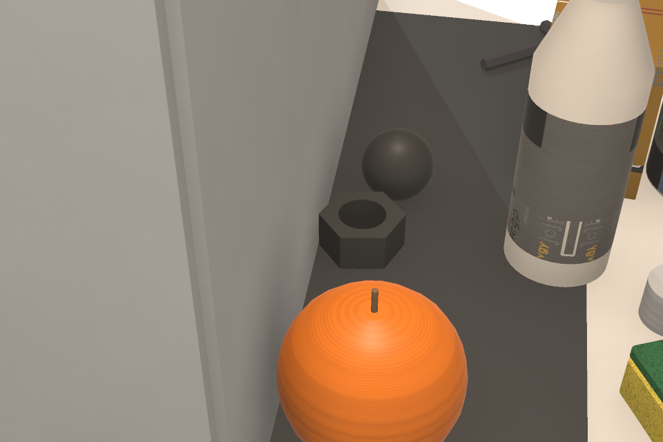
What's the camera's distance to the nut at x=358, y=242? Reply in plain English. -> Somewhere near 17.5 inches.
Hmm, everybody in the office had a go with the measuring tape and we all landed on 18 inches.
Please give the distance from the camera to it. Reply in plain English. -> That's 18 inches.
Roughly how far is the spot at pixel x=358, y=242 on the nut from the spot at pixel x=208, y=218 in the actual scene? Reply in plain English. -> It comes to 8.6 inches.
